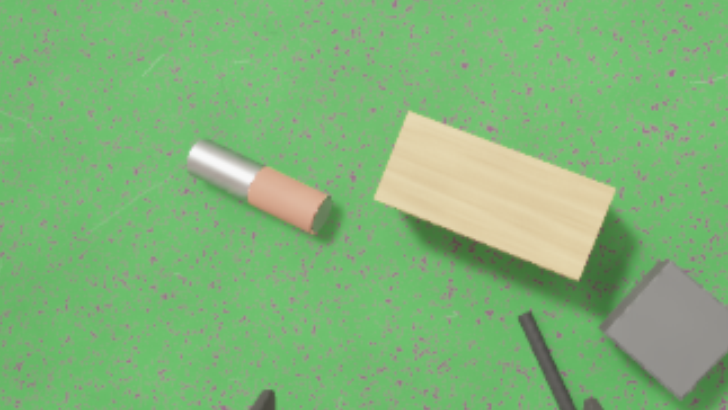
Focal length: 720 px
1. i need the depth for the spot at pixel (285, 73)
26.5 centimetres.
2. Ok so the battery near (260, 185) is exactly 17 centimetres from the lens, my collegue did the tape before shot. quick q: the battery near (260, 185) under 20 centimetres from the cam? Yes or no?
Yes.
